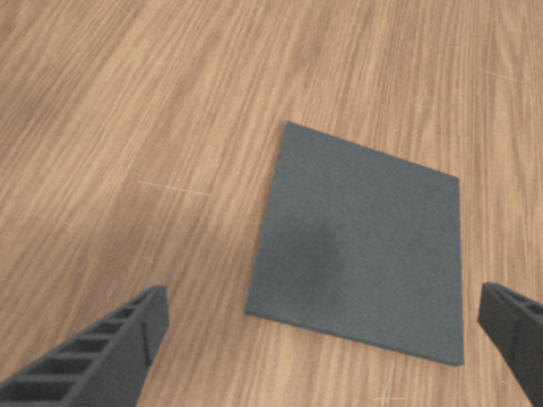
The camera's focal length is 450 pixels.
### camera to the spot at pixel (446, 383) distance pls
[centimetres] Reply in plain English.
The scene depth at the spot at pixel (446, 383) is 18.1 centimetres.

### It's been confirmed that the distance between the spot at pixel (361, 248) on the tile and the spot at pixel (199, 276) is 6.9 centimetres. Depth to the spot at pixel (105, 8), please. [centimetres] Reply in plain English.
The camera sees the spot at pixel (105, 8) at a depth of 22 centimetres.

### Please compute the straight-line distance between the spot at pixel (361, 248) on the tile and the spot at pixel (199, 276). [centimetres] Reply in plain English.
The Euclidean distance from the spot at pixel (361, 248) on the tile to the spot at pixel (199, 276) measures 6.9 centimetres.

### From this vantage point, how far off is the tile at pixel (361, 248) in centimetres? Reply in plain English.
The tile at pixel (361, 248) has a depth from the camera of 19 centimetres.

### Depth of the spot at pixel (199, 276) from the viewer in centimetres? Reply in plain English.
Relative to the camera, the spot at pixel (199, 276) sits at a depth of 17.3 centimetres.

